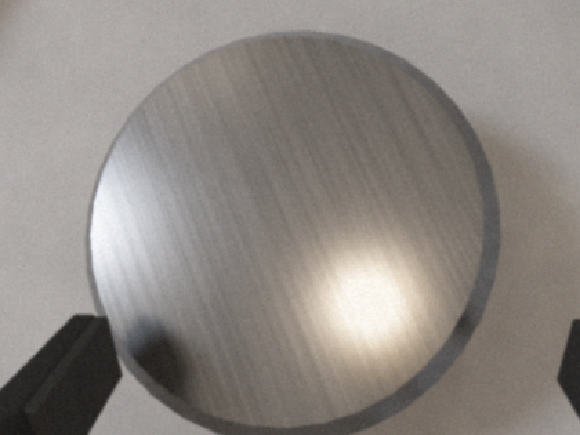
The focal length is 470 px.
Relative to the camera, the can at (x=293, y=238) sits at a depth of 3.6 inches.
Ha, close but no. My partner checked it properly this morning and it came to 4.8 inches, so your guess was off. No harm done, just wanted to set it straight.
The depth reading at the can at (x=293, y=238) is 4.8 inches.
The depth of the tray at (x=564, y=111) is 6.4 inches.
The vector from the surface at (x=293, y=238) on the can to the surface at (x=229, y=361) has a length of 1.4 inches.
